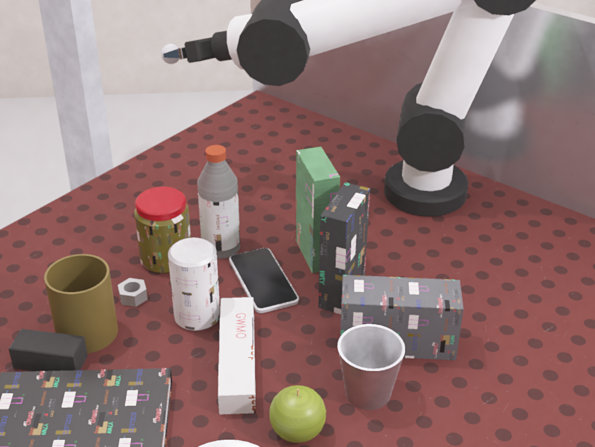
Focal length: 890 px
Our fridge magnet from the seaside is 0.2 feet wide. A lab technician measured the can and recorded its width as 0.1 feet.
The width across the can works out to 0.1 feet.
